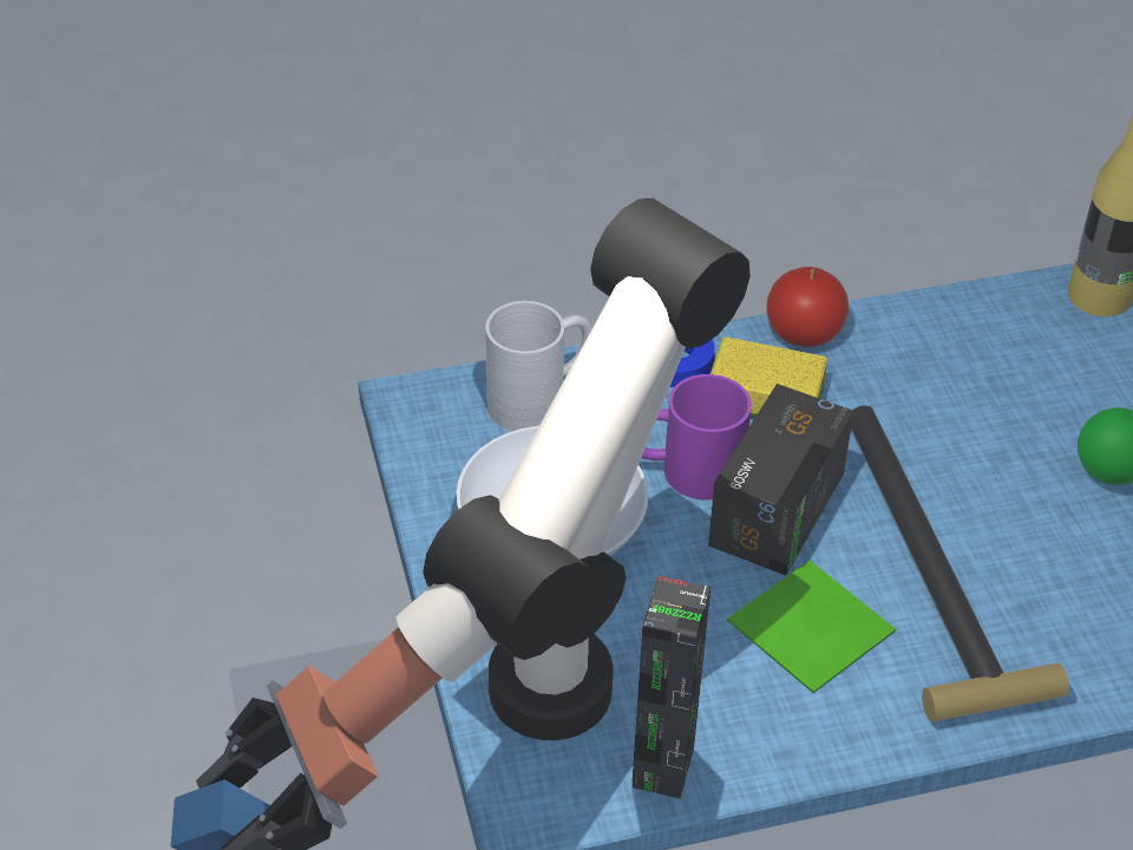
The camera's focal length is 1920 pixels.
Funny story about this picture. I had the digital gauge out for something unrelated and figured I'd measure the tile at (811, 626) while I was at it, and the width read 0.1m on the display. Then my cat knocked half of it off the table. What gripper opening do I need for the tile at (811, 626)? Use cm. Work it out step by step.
Physical size = 10.0 cm (given)
There's nothing to calculate: the width is 10.0 cm.
